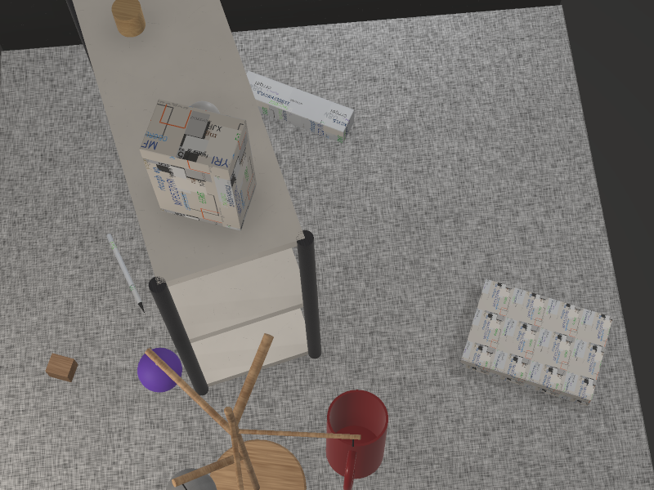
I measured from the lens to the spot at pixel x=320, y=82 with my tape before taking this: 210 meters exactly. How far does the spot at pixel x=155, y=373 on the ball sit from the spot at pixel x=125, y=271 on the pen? 0.38 meters
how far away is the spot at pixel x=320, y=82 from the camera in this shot About 1.93 meters, going by the photo. Is 210 meters a typo?
